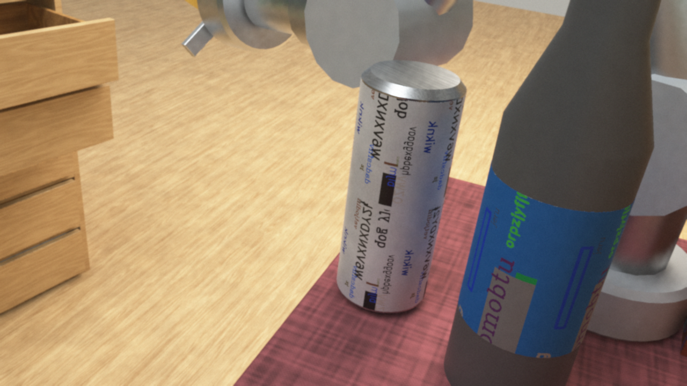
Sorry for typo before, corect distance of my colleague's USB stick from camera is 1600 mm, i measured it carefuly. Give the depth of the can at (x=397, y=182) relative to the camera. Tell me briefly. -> The depth of the can at (x=397, y=182) is 311 mm.
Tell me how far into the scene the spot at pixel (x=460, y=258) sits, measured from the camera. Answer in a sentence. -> The spot at pixel (x=460, y=258) is at a depth of 414 mm.
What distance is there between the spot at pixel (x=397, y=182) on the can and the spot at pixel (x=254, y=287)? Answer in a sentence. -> Measured point to point, the spot at pixel (x=397, y=182) on the can and the spot at pixel (x=254, y=287) are 1075 mm apart.
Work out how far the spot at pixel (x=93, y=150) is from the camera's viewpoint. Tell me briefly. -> The spot at pixel (x=93, y=150) sits 1828 mm from the camera.
